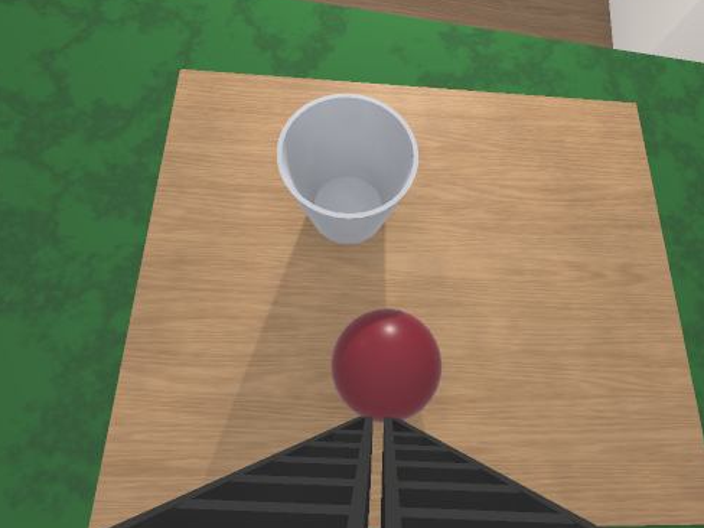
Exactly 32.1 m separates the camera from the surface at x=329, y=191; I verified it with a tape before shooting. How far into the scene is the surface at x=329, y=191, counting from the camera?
Roughly 32.1 centimetres. The 32.1 m figure must have the wrong number or unit.

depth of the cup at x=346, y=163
approximately 31 centimetres

